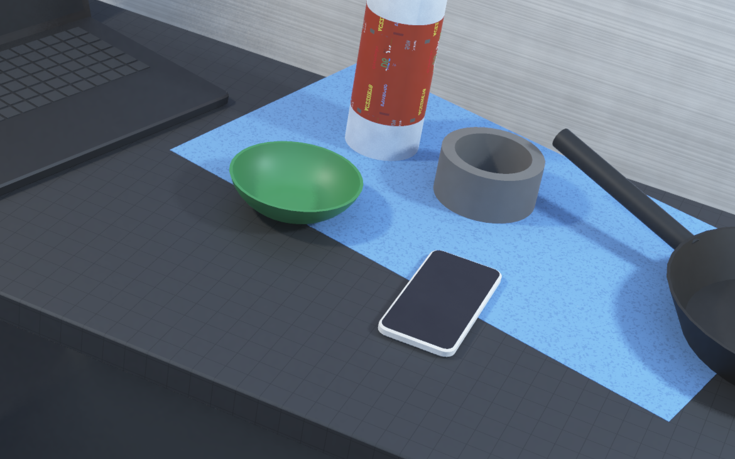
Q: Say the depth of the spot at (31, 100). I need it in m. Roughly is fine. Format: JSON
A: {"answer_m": 1.5}
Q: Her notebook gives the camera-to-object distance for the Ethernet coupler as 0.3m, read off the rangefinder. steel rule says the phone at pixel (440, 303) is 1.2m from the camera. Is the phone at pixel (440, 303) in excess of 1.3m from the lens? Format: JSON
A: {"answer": false}
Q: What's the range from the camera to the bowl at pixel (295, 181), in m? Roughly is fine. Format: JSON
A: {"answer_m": 1.3}
